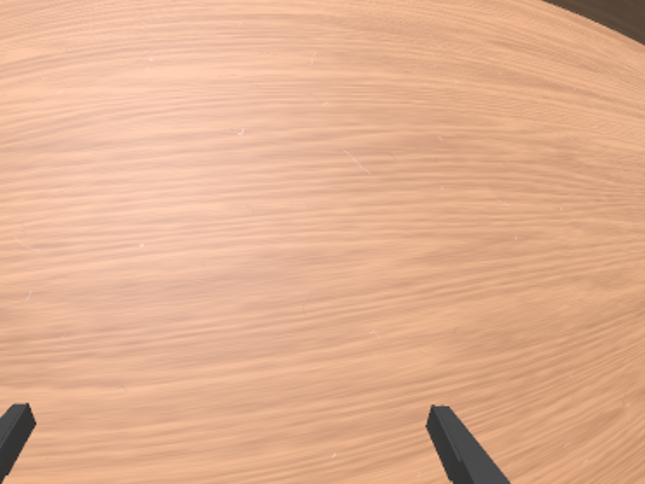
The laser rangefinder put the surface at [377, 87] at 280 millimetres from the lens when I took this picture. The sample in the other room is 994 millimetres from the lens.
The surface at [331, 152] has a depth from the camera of 244 millimetres.
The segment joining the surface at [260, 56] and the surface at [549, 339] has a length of 254 millimetres.
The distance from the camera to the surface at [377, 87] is 280 millimetres.
